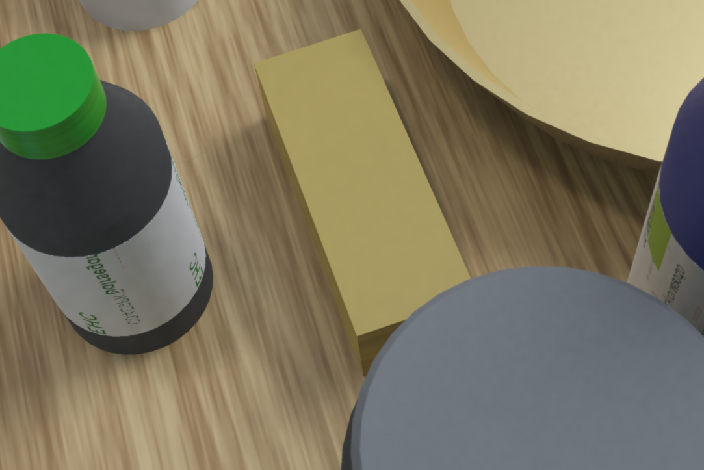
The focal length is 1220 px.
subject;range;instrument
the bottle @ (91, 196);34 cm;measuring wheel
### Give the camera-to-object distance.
34 cm

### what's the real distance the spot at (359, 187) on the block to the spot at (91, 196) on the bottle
10 cm

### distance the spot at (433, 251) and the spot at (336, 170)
4.5 cm

